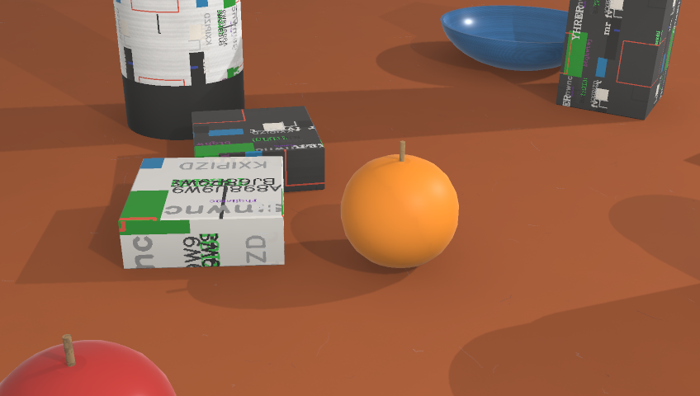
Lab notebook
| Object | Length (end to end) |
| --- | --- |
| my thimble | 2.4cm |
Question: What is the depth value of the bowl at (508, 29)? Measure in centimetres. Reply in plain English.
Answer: Roughly 80.9cm from the viewpoint.

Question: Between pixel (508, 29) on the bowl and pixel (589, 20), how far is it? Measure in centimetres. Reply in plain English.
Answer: Estimated: 20.8cm.

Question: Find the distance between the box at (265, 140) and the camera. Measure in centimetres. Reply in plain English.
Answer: Looks like 48.4cm.

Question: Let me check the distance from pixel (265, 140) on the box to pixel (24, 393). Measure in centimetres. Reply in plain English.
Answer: ~27.4cm

